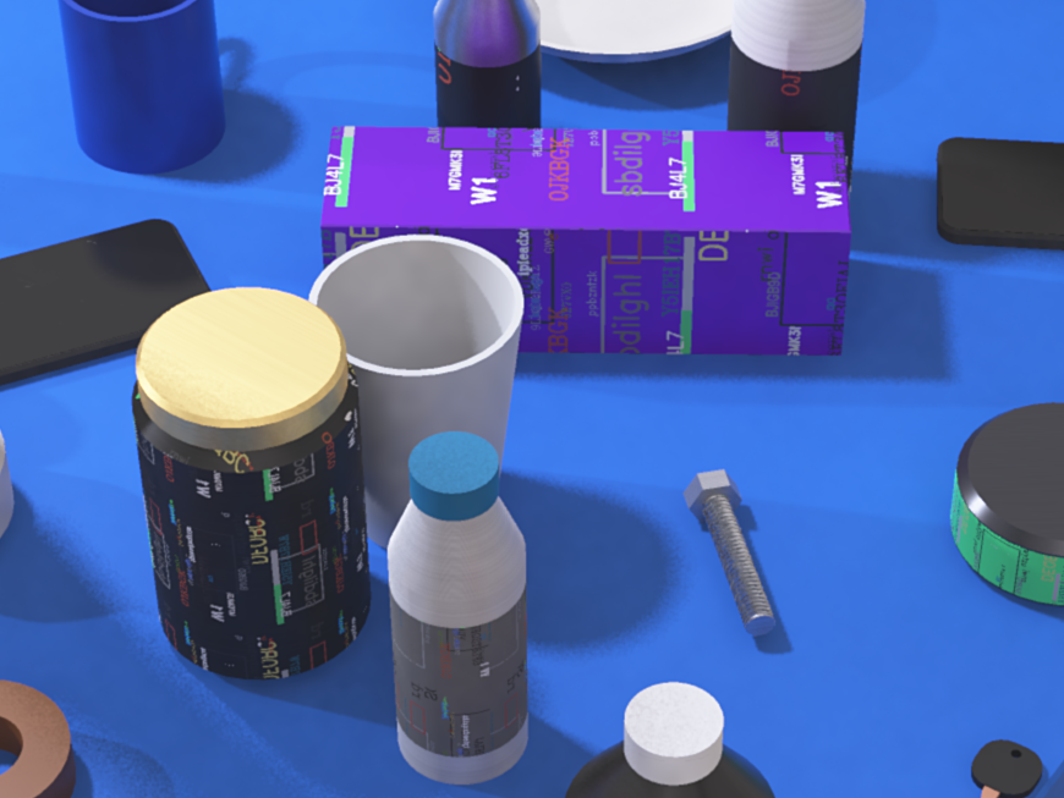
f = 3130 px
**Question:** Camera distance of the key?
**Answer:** 112.2cm.

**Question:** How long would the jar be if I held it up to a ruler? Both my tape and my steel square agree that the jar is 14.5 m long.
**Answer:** That 14.5 m doesn't fit this picture. I'd estimate 14.5cm.

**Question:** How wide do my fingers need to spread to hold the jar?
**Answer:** 7.7cm.

